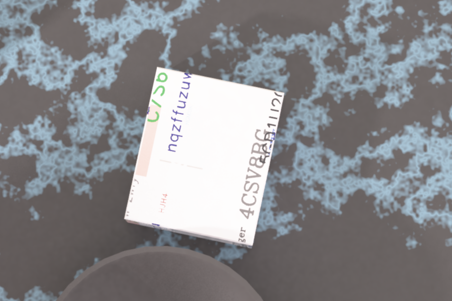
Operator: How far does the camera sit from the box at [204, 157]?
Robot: About 80.1 cm
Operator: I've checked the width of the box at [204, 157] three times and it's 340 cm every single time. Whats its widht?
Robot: It looks closer to 7.2 cm, so I'd double-check that 340 cm.
